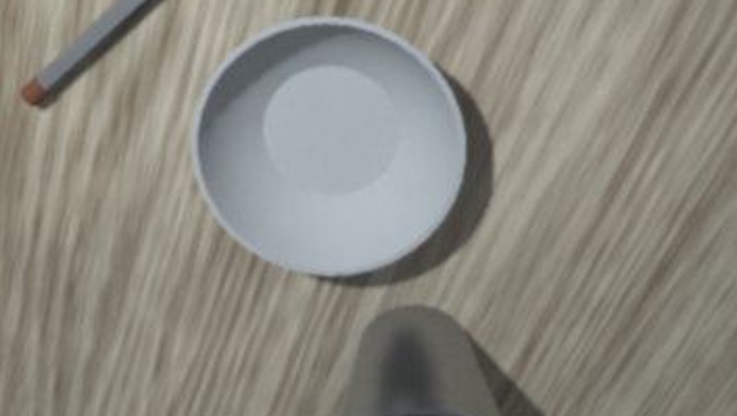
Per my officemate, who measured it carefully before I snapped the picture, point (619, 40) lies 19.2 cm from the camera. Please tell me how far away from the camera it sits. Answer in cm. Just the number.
19.2
